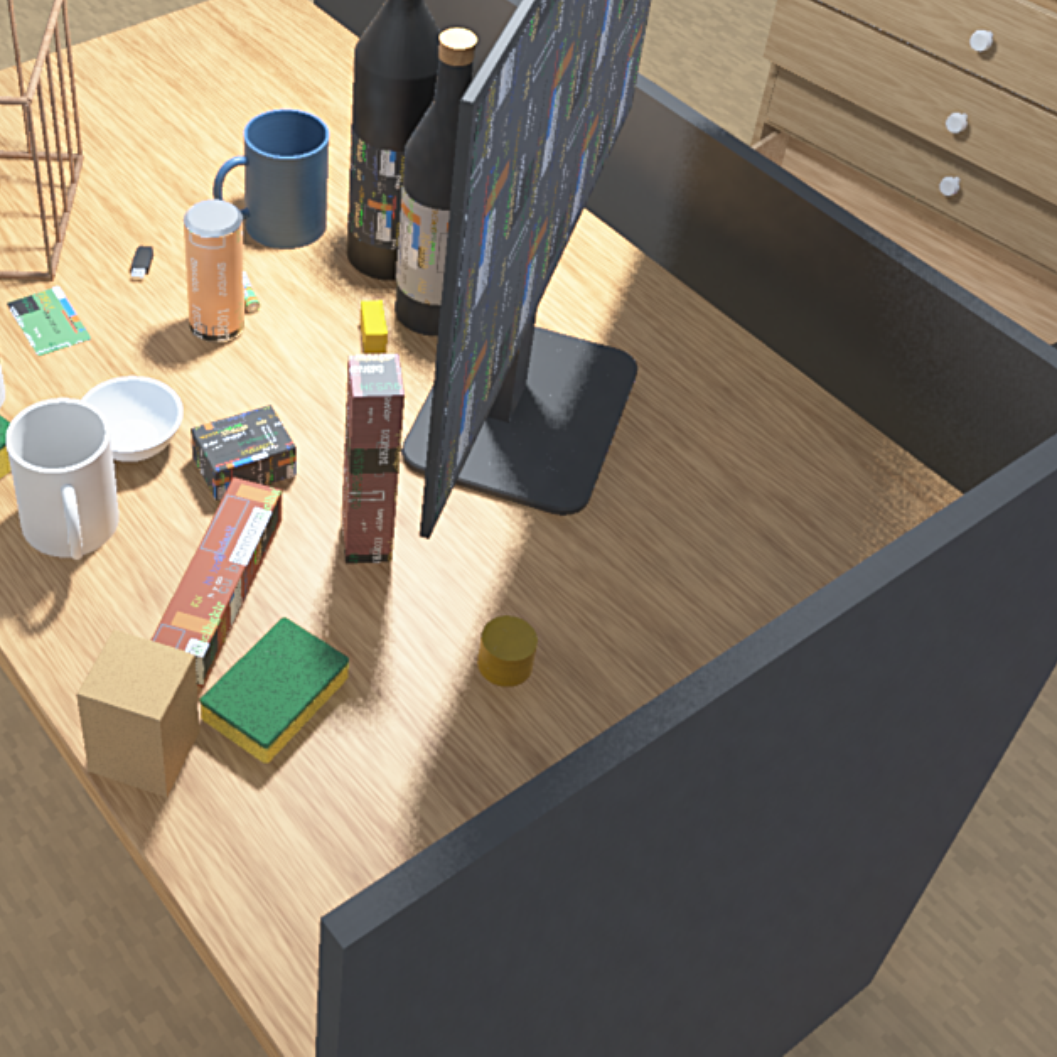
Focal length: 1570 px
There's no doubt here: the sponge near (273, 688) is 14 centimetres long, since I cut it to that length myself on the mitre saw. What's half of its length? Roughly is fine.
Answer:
7 centimetres
